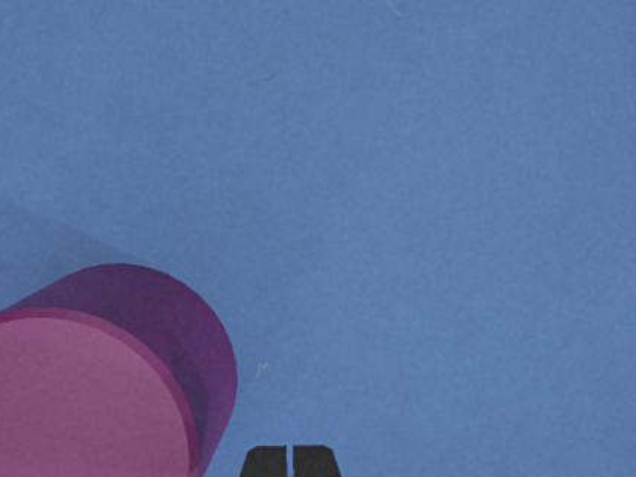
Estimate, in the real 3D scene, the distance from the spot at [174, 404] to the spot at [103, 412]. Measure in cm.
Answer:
They're about 1 centimeter apart.
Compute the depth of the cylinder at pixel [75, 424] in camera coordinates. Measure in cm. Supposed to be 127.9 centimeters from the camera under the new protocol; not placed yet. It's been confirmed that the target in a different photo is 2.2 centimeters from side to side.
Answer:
Approximately 11.6 centimeters.
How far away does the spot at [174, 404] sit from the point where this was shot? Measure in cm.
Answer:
Roughly 11.5 centimeters from the viewpoint.
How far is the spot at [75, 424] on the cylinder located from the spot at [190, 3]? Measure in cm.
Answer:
Straight line: 6.9 centimeters.
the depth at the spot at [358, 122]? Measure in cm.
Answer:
14.3 centimeters.
